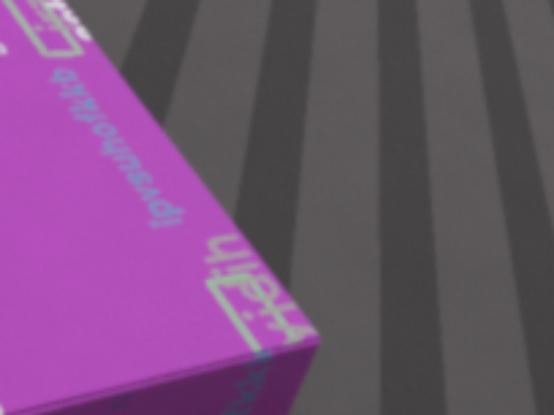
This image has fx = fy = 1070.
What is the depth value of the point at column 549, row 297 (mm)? Roughly 326 mm.
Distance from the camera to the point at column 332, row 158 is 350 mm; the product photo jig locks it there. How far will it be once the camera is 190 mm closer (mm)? That would be 160 mm.
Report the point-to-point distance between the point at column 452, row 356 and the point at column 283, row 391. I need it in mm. It comes to 64 mm.
